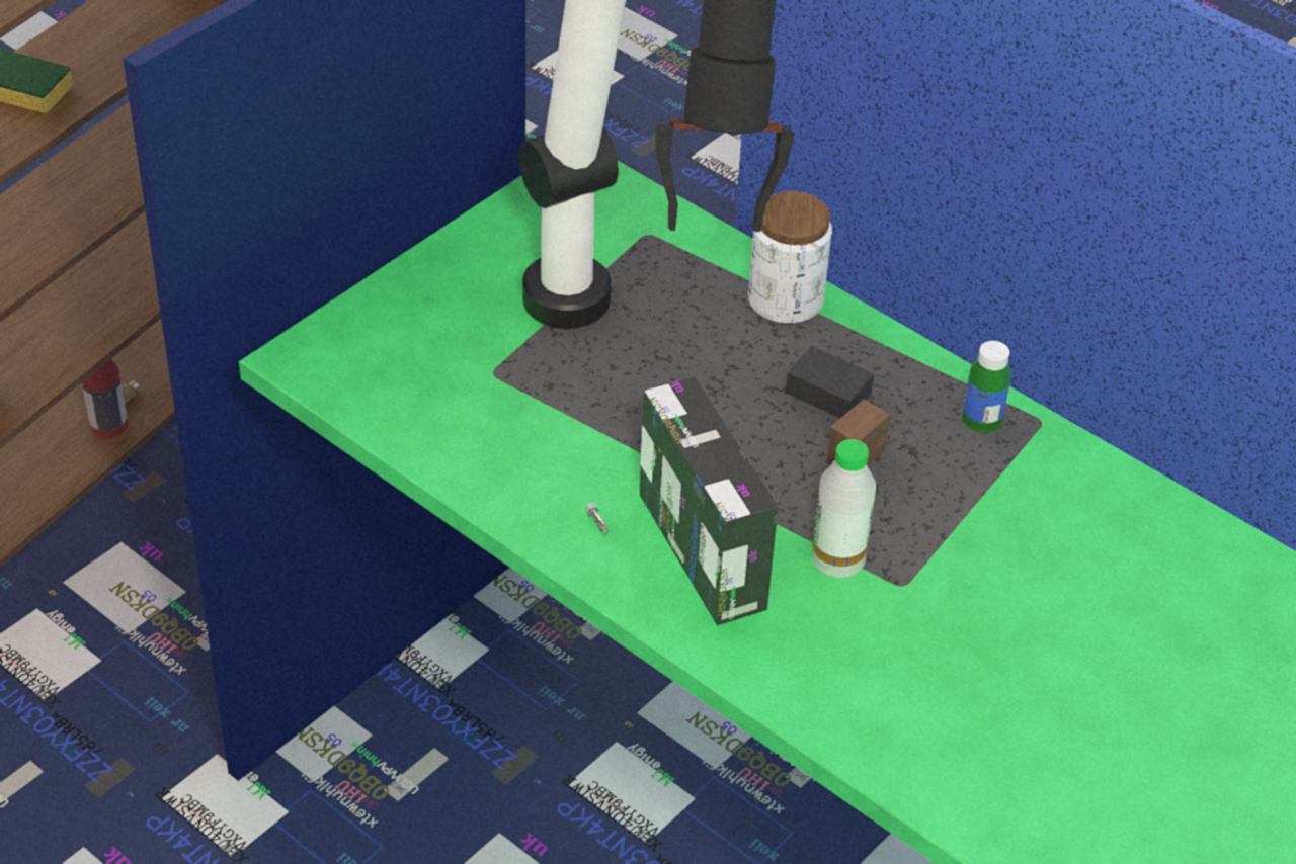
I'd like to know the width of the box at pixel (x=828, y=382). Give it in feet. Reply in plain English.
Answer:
Just about 0.2ft.
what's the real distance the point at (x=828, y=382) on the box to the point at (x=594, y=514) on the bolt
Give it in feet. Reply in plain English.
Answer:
Estimated: 1ft.
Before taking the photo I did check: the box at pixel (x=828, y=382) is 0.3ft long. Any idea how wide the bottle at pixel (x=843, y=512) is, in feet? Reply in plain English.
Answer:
0.2ft
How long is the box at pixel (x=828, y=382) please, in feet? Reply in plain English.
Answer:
You said it's 0.3ft.
